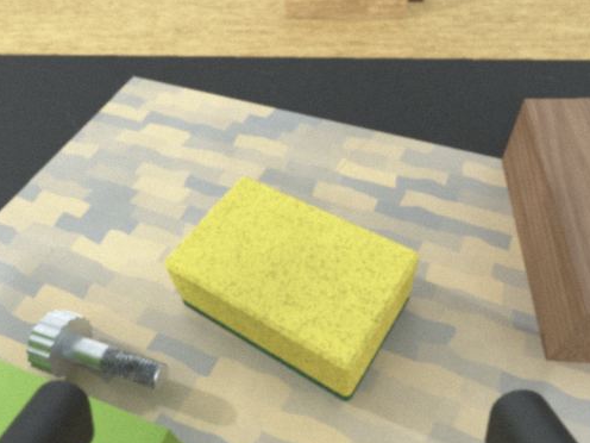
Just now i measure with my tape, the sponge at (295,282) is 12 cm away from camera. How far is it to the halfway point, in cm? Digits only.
6

